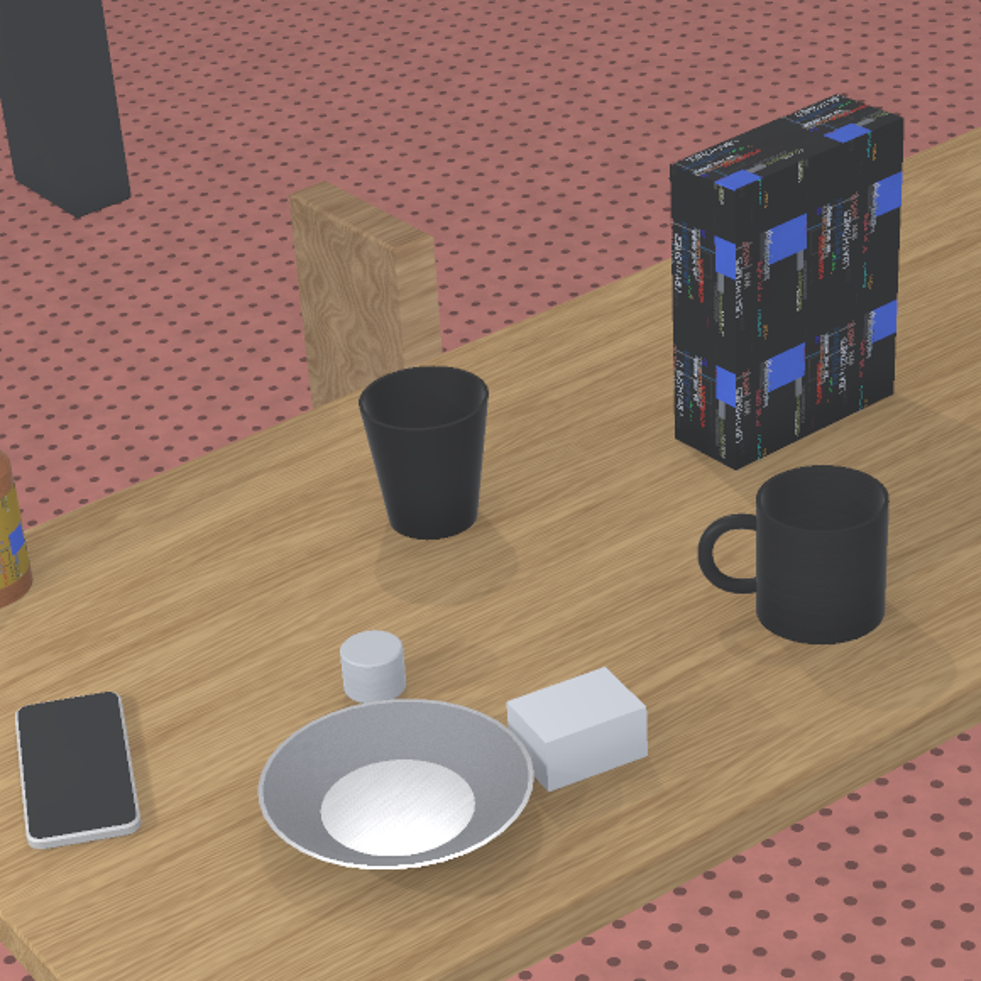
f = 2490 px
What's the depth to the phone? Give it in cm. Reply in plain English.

The phone is at a depth of 156 cm.

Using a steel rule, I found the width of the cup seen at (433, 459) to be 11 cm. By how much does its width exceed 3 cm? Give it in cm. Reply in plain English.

Going by the figure you gave, it's 8 cm.

